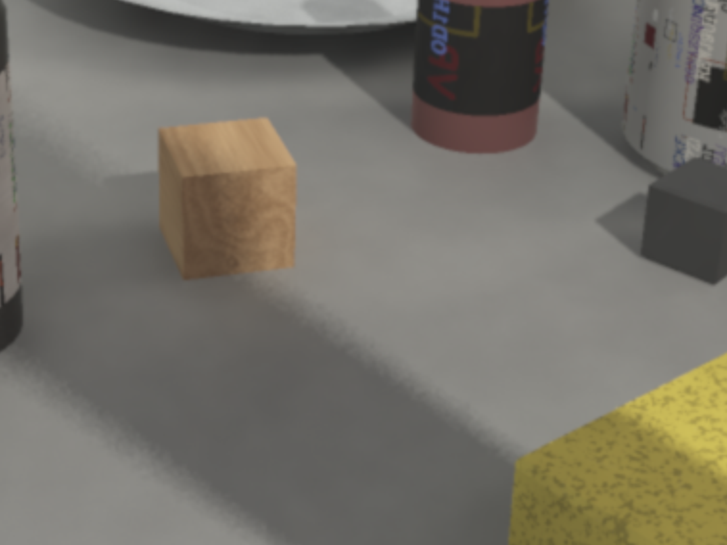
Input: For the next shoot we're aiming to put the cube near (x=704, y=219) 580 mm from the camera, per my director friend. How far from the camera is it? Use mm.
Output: 579 mm.
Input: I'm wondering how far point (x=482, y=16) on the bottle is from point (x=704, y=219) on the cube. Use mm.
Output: 115 mm.
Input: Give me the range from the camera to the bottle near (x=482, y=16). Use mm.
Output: 638 mm.
